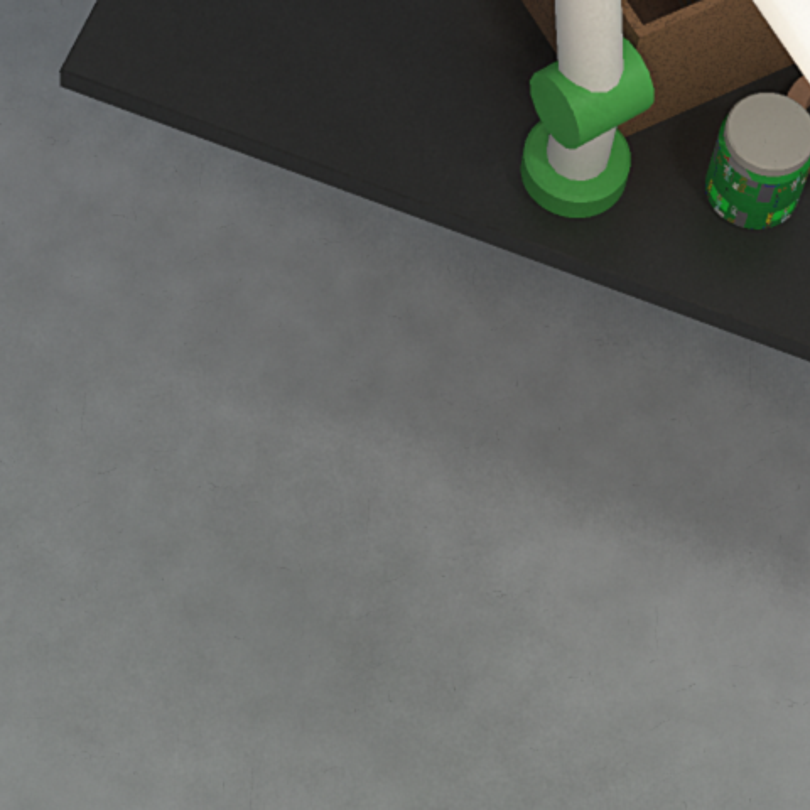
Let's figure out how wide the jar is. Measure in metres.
0.08
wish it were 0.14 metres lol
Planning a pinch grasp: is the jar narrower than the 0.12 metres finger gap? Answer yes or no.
Yes
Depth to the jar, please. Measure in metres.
2.67
